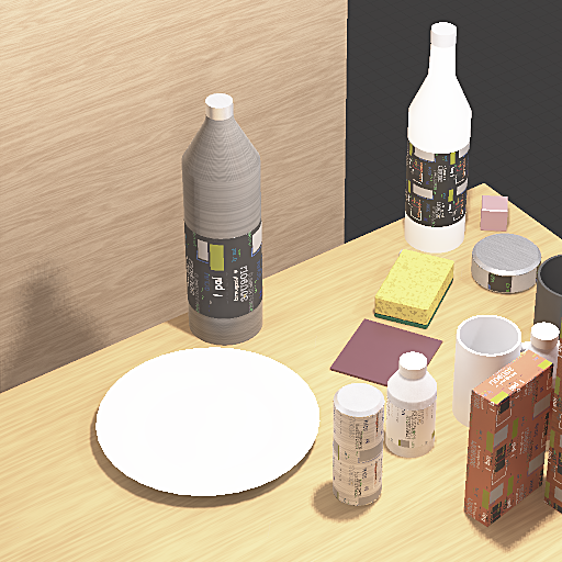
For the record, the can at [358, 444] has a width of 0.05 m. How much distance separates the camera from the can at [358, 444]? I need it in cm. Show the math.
Real size = 5.0 cm (given)
Endpoints: (333, 444), (382, 444)
Size in pixels = 382 − 333 = 49 px
Focal length ≈ 2010 px
Depth = focal length × real size ÷ size in pixels = 2010 × 5.0 ÷ 49 = 205.1 cm
